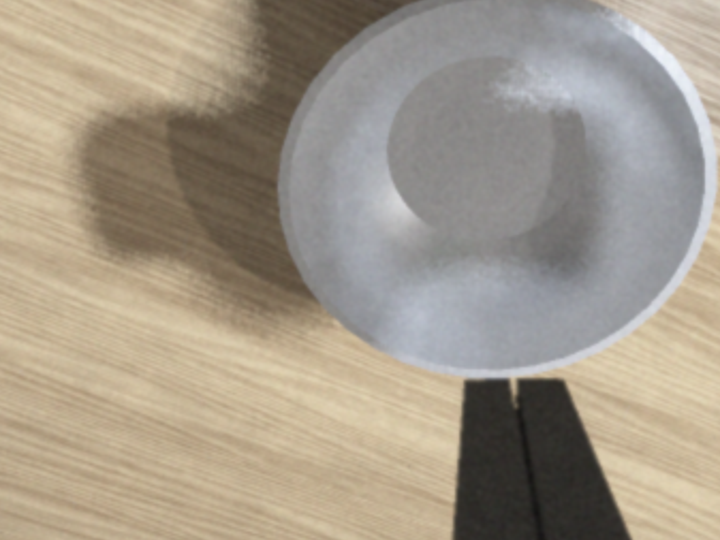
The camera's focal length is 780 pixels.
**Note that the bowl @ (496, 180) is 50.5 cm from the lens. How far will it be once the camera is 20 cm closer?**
That would be 30.5 cm.

